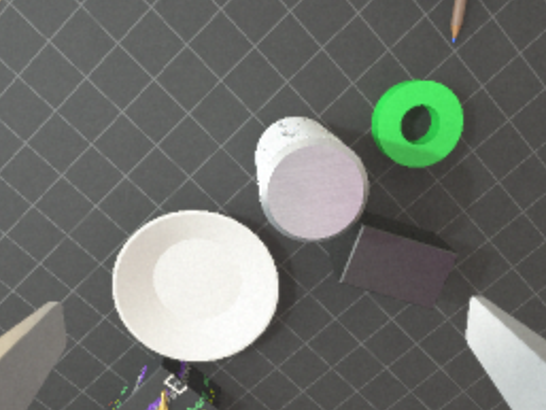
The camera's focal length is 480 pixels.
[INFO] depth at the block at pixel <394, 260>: 37.5 cm
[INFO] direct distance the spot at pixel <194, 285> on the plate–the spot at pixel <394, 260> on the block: 17.5 cm
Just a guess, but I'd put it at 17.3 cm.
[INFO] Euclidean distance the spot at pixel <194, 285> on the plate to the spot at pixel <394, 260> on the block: 17.5 cm
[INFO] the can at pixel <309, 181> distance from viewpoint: 28.2 cm
